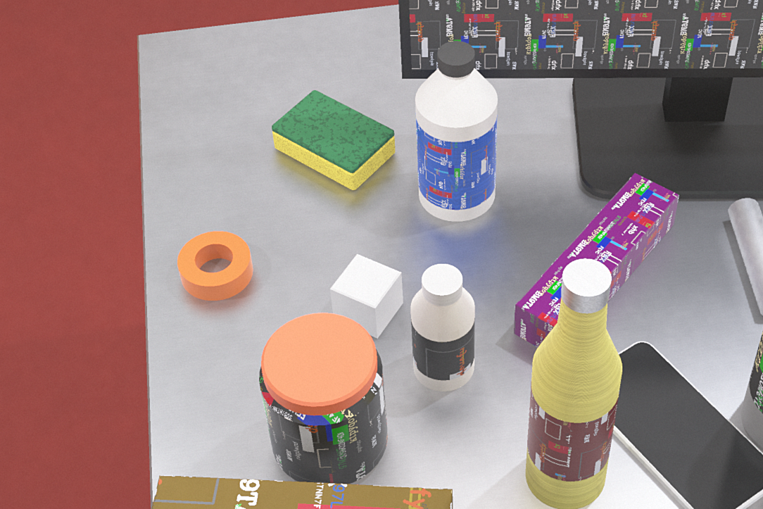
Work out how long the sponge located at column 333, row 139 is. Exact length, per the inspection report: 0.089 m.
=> 0.089 m
